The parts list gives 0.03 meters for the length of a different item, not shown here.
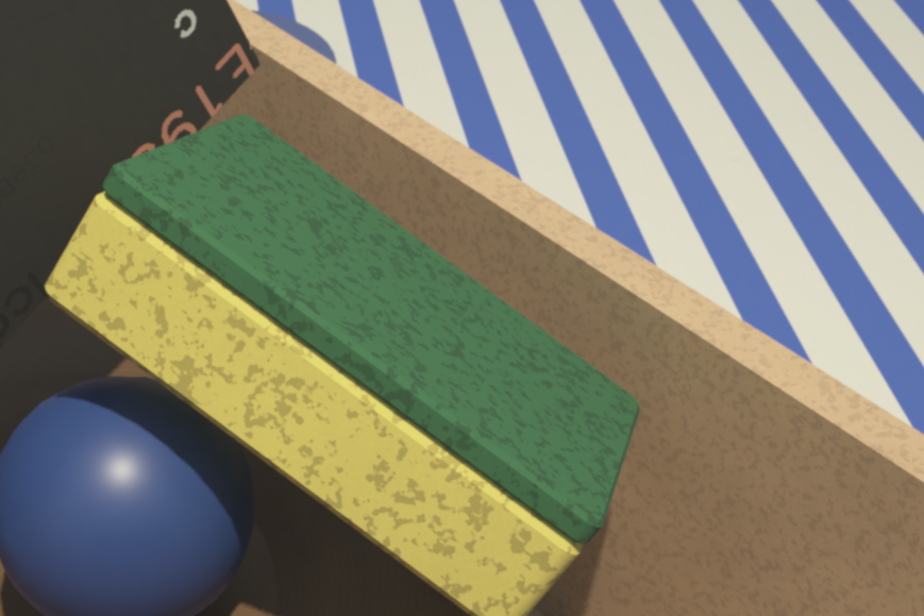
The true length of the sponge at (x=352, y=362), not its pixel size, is 0.109 meters.
